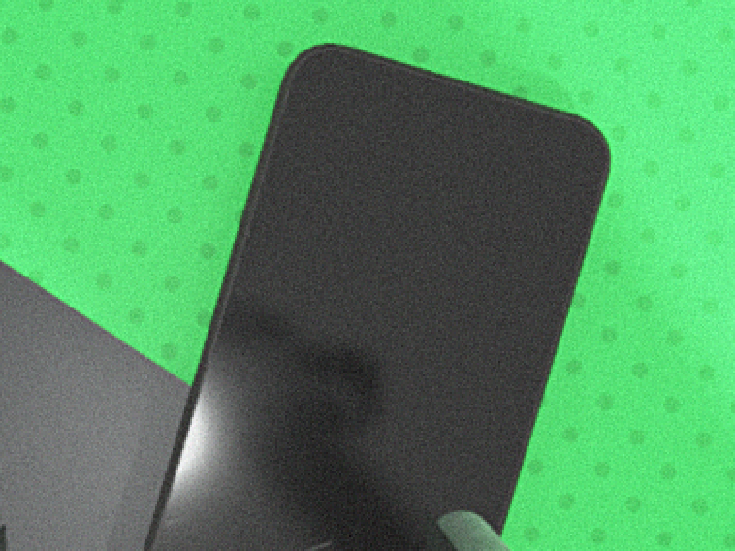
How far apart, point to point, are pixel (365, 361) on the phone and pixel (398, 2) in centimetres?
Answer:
8 centimetres.
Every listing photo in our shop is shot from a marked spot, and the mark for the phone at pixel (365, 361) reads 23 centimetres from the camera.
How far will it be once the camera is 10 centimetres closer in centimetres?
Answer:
13 centimetres.
